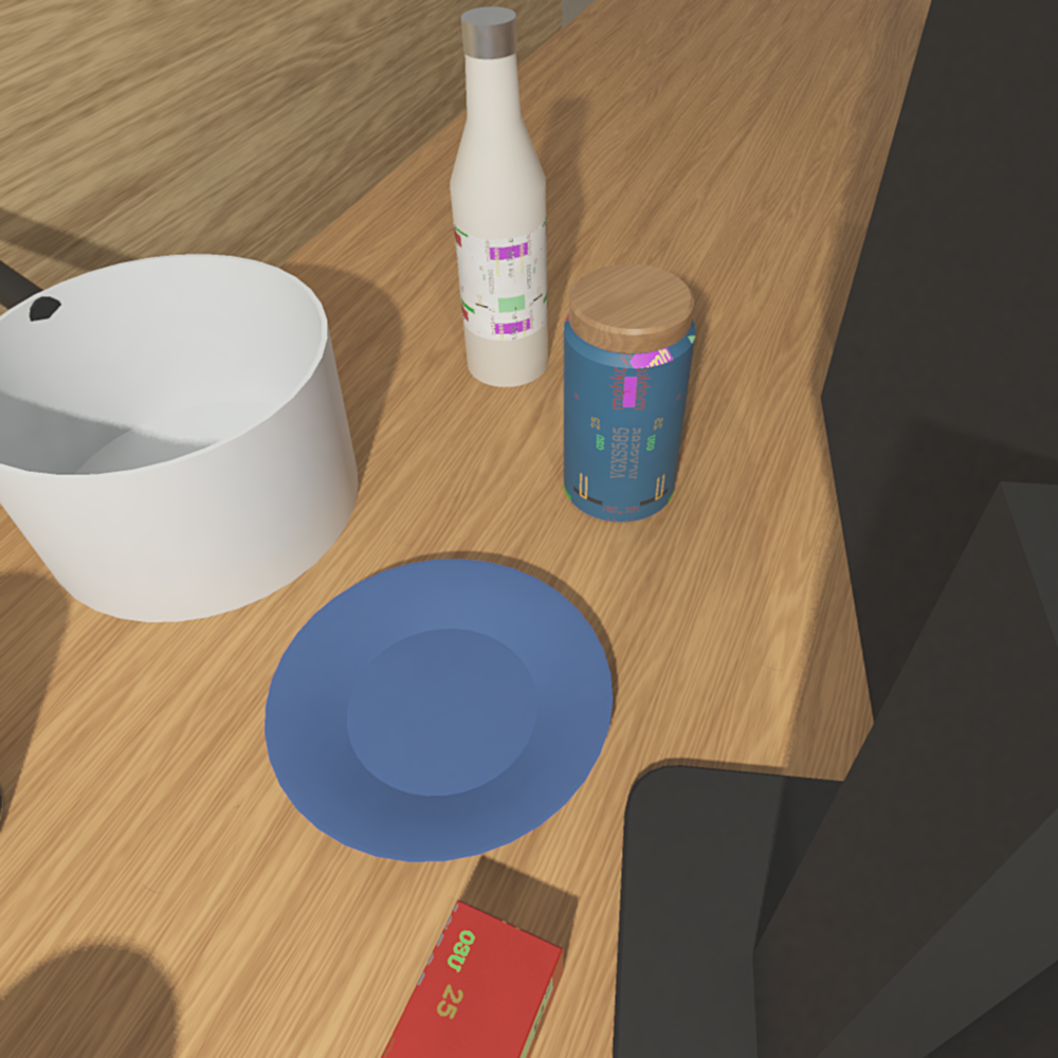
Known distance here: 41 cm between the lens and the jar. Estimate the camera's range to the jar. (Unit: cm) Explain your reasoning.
Distance from the camera ≈ 41.0 cm, as given
No estimate is needed, so the answer is 41.0 cm.
